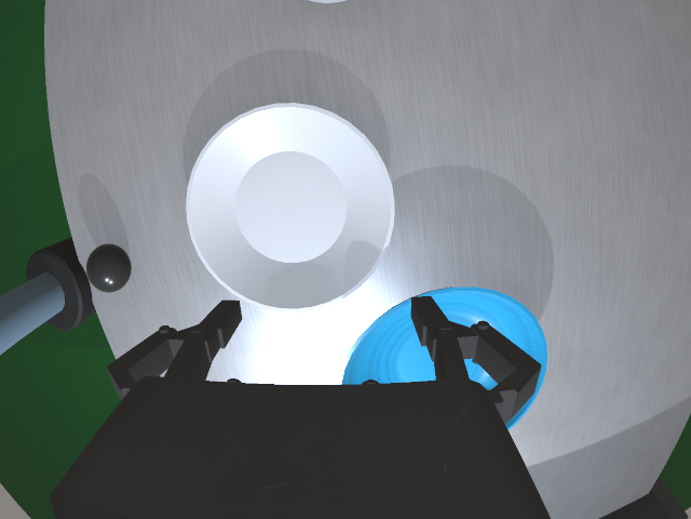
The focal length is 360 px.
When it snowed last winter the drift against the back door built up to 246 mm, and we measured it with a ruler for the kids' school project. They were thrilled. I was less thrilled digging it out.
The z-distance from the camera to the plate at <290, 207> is 266 mm.
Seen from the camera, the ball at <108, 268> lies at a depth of 247 mm.
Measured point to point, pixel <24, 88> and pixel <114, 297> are 1705 mm apart.
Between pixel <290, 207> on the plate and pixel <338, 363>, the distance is 145 mm.
